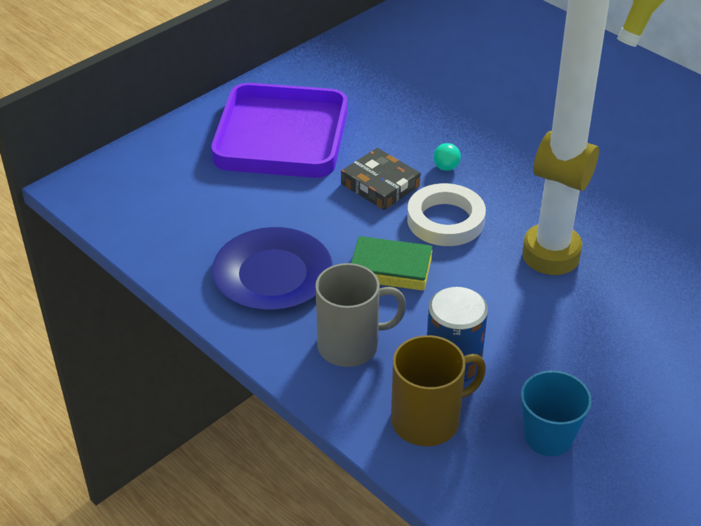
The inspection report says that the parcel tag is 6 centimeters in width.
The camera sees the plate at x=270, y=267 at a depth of 165 centimeters.
